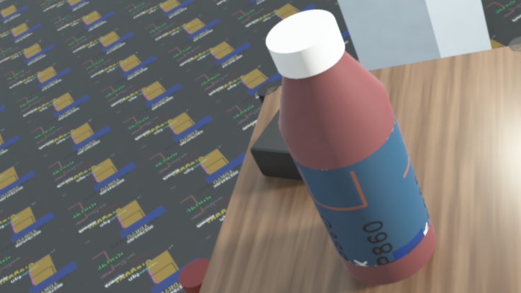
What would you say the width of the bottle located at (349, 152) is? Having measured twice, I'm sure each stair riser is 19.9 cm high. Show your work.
Distance from the camera ≈ 34.2 cm
Endpoints: (297, 166), (398, 128)
Span in pixels = √((398 − 297)² + (166 − 128)²) = 108 px
Focal length ≈ 770 px
True span = distance from the camera × span in pixels ÷ focal length = 34.2 × 108 ÷ 770 = 4.8 cm
